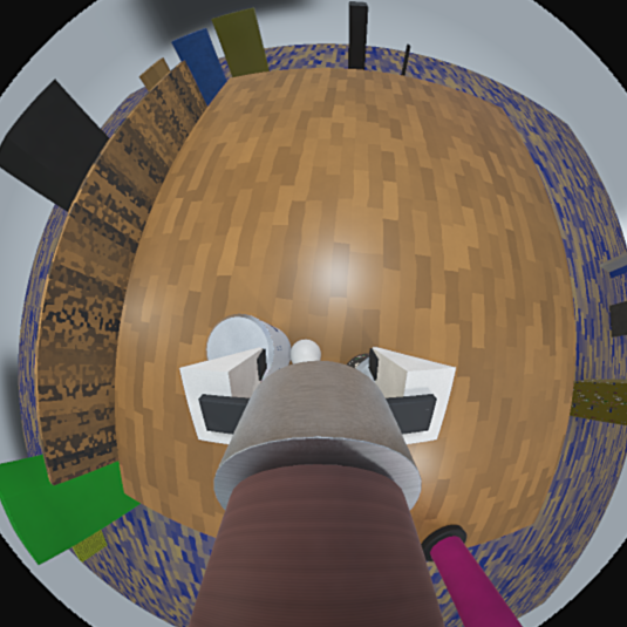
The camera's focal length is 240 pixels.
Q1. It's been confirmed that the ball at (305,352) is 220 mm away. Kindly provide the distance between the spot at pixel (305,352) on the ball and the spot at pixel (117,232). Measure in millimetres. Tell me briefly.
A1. 430 mm

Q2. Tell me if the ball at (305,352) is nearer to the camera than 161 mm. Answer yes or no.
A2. no

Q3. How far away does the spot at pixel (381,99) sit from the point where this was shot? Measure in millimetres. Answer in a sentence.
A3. That's 318 mm.

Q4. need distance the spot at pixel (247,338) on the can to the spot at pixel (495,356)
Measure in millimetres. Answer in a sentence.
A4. It comes to 281 mm.

